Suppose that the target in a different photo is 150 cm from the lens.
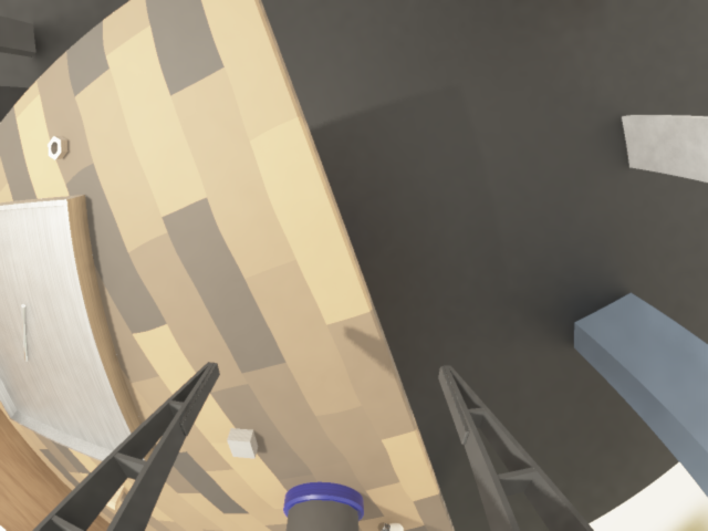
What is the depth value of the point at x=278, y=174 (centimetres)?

The distance between the lens and the point at x=278, y=174 is 19.3 cm.

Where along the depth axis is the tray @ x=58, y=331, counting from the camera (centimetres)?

In camera coordinates, the tray @ x=58, y=331 has a depth of 22.3 cm.

